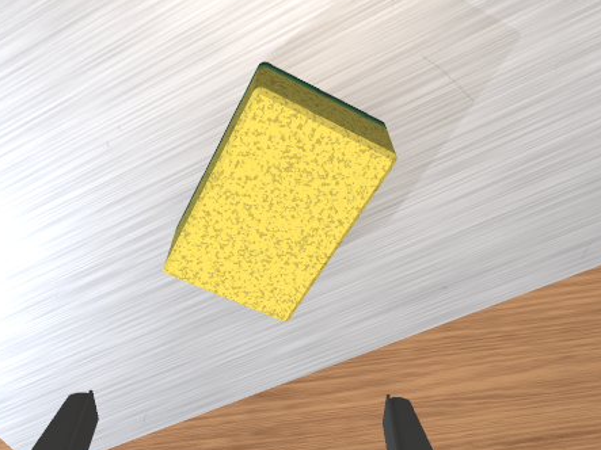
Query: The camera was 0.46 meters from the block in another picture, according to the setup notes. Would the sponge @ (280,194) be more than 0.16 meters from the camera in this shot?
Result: Yes
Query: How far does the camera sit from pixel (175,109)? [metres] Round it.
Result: 0.23 meters
